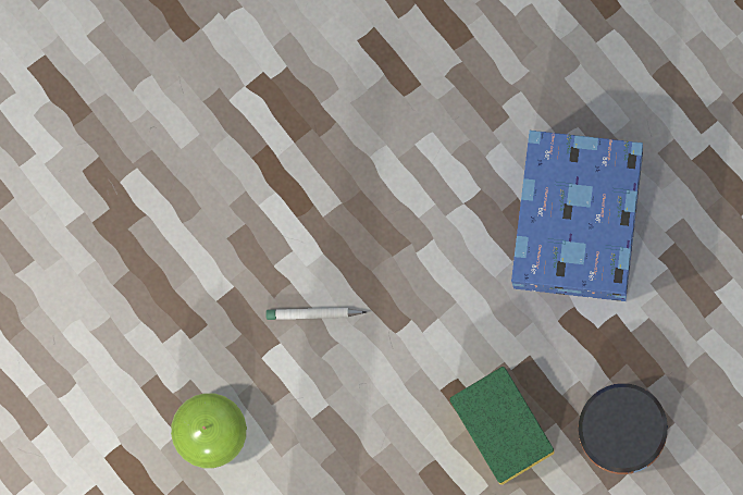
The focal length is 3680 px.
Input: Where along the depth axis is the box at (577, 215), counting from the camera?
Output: About 3.49 m from the camera.
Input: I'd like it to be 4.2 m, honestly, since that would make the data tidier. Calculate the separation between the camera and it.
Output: I'd say 3.49 m.
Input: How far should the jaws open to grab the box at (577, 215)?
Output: My estimate is 0.11 m.
